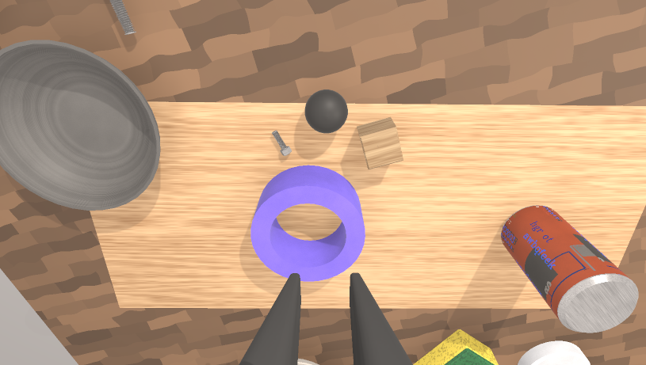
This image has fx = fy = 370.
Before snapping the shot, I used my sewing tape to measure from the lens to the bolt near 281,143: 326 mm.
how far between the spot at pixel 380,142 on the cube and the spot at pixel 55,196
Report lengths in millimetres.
278 mm
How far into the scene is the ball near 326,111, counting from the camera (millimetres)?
That's 284 mm.
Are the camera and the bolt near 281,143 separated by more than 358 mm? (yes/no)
no
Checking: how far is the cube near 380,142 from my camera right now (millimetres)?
300 mm from the camera.
